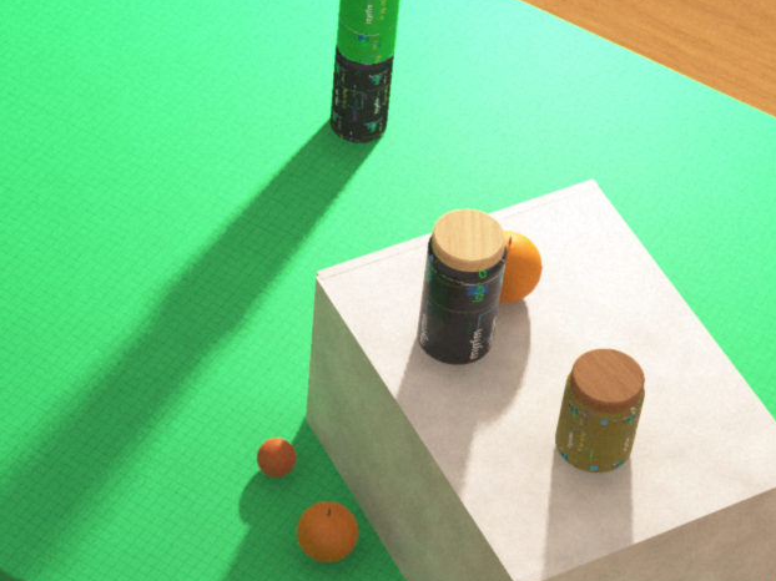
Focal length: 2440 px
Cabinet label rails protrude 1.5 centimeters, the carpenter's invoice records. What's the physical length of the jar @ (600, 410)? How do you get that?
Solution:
Distance from the camera ≈ 220.5 cm
Edges: (585, 471), (614, 349)
Size in pixels = √((614 − 585)² + (471 − 349)²) = 125 px
True size = distance from the camera × size in pixels ÷ focal length = 220.5 × 125 ÷ 2440 = 11.3 cm
